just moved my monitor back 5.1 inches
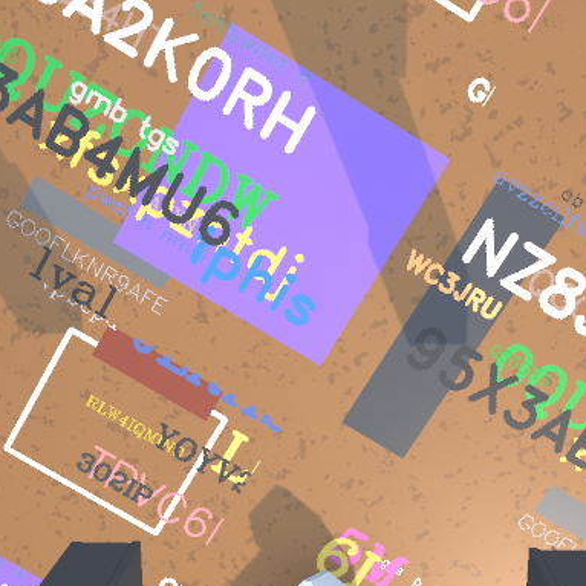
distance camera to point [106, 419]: 7.4 inches.
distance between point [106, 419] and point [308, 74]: 4.6 inches.
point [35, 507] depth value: 7.7 inches.
